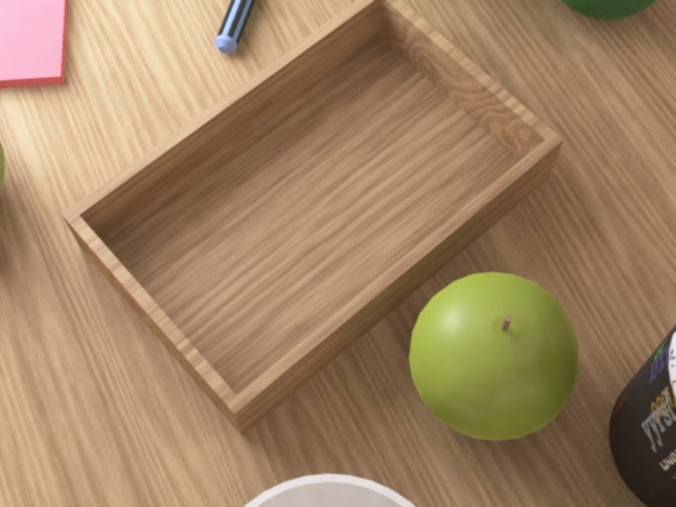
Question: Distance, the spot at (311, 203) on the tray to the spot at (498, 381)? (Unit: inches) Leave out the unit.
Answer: 5.3

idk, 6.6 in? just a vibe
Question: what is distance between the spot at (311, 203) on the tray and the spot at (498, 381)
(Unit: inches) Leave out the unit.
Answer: 5.3

